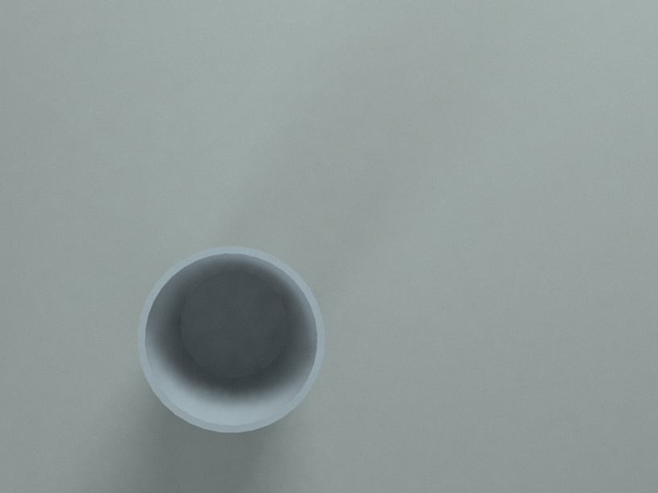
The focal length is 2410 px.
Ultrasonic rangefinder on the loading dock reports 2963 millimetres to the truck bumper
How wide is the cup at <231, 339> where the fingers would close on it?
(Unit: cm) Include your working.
Distance ≈ 96.0 cm
Edges: (137, 339), (324, 339)
Size in pixels = 324 − 137 = 187 px
True size = distance × size in pixels ÷ focal length = 96.0 × 187 ÷ 2410 = 7.4 cm
